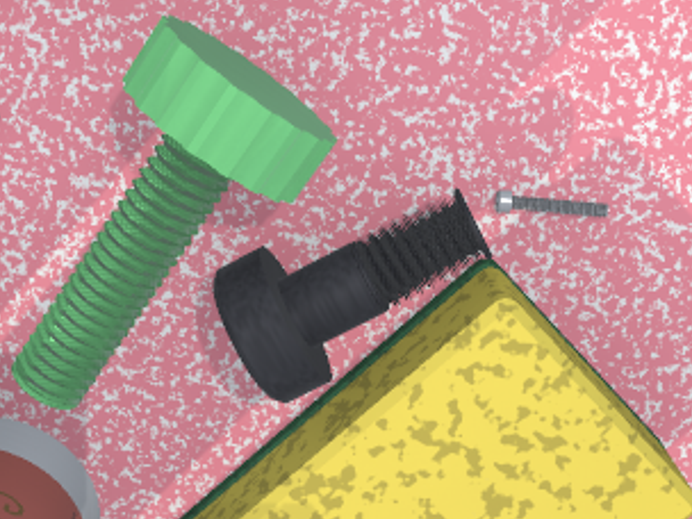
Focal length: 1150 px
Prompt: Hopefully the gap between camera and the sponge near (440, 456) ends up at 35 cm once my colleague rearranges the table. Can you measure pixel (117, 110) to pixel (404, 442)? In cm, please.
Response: roughly 8.7 cm

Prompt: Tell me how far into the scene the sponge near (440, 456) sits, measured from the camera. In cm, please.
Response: Maybe 22.5 cm.

